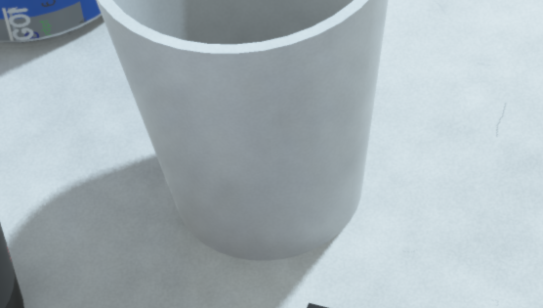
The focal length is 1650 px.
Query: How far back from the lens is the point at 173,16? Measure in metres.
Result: 0.453
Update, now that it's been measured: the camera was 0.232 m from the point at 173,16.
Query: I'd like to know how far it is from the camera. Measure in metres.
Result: 0.232
